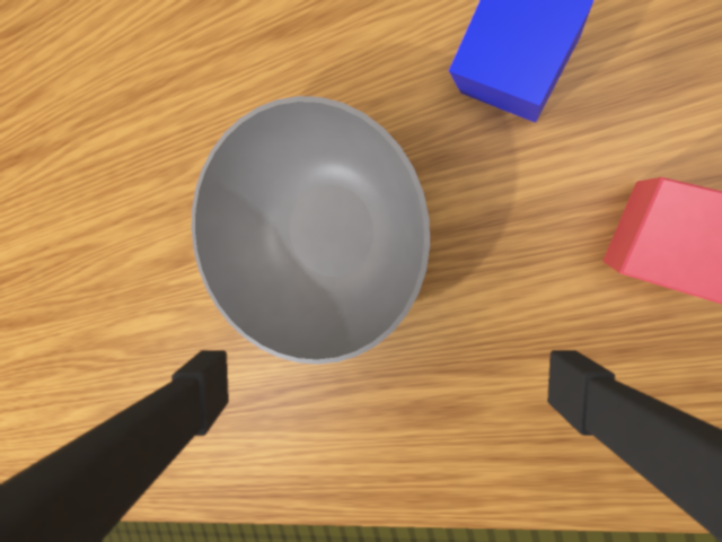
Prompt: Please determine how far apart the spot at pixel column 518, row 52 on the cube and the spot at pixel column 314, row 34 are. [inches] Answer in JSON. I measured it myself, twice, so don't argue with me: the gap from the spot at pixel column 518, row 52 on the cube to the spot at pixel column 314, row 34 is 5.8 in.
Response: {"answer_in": 5.8}

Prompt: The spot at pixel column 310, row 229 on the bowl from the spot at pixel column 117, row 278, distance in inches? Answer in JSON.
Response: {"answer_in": 8.1}

